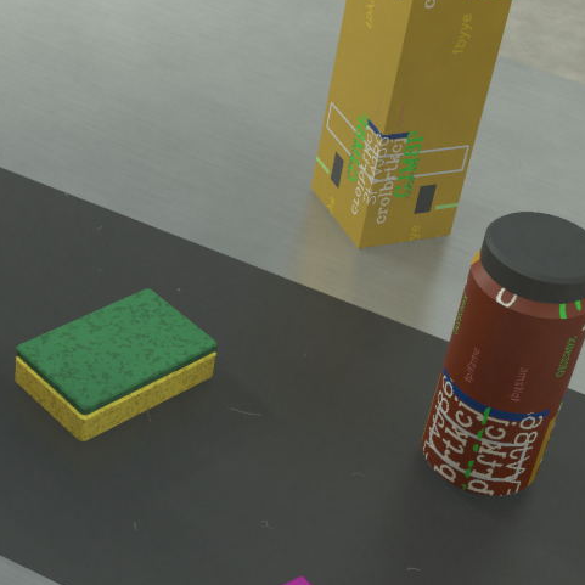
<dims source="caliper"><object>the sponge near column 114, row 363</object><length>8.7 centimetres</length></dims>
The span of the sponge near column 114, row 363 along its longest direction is 8.7 centimetres.
